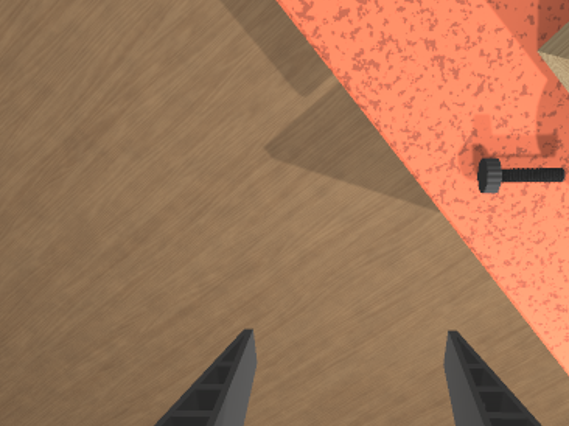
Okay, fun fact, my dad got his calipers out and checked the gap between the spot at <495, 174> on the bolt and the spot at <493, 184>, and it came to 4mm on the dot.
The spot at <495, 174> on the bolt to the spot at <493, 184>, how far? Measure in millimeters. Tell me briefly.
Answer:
I'll go with the given 4mm.
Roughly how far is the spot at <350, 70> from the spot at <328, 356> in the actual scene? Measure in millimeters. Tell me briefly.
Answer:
I get 1033mm.
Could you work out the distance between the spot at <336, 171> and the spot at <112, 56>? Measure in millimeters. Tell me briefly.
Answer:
456mm
